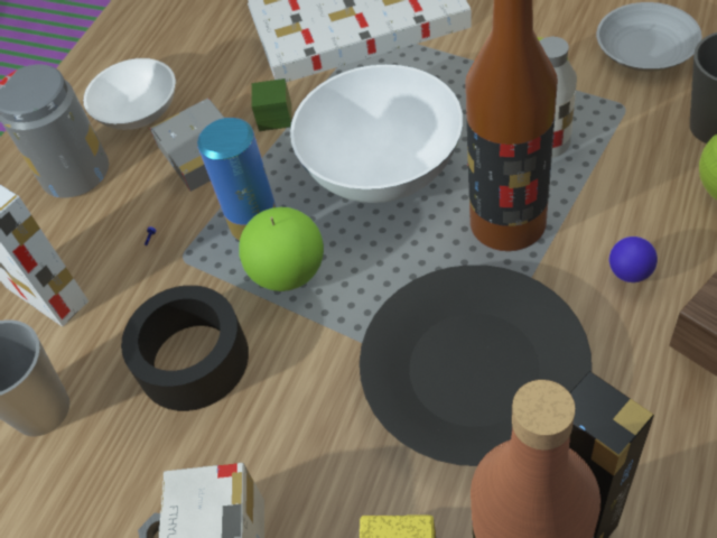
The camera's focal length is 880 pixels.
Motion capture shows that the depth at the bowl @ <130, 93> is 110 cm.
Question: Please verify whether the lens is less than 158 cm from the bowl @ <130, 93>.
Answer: yep

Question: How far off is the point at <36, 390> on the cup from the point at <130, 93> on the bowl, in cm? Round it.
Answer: Going straight from the point at <130, 93> on the bowl to the point at <36, 390> on the cup covers 46 cm.

